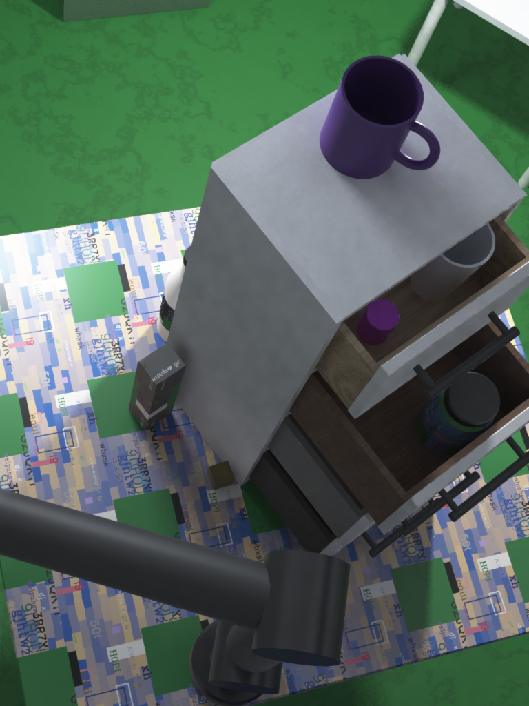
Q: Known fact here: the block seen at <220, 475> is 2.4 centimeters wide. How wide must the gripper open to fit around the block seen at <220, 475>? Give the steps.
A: True span: about 2.4 cm (as stated)
No estimate is needed, so the answer is 2.4 cm.
